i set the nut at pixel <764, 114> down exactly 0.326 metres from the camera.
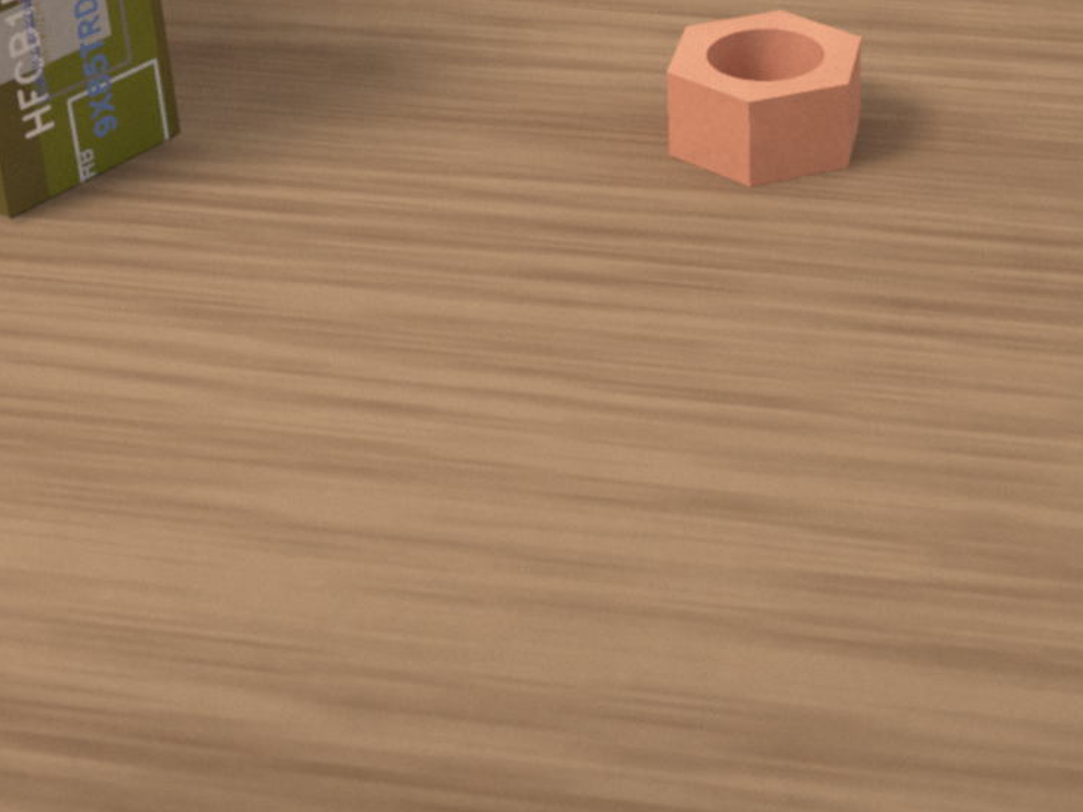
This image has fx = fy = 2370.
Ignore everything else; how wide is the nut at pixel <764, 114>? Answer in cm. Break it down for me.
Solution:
Depth = 32.6 cm, as given
Endpoints: (667, 98), (858, 98)
Size in pixels = 858 - 667 = 191 px
Physical size = depth × size in pixels / focal length = 32.6 × 191 / 2370 = 2.6 cm
